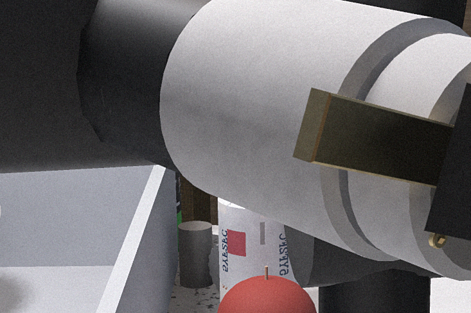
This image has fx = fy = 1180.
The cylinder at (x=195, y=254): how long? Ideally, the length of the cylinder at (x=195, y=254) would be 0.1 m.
0.06 m
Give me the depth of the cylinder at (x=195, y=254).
1.06 m
